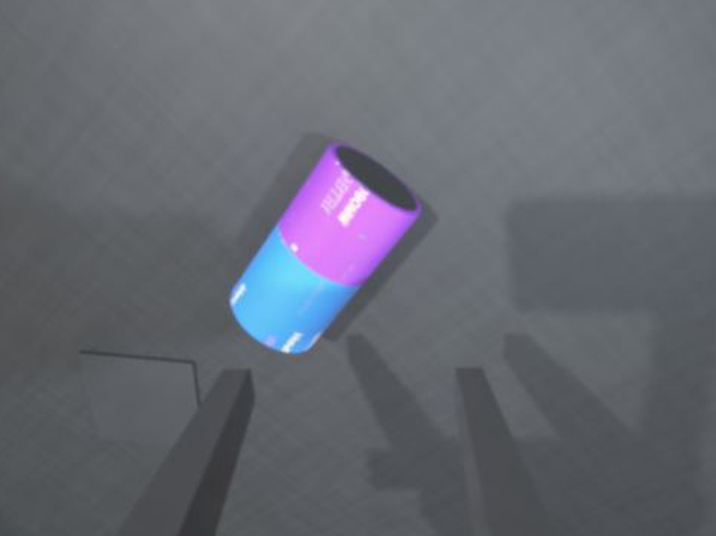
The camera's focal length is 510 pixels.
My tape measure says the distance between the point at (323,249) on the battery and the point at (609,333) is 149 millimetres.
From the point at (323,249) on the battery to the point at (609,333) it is 149 millimetres.
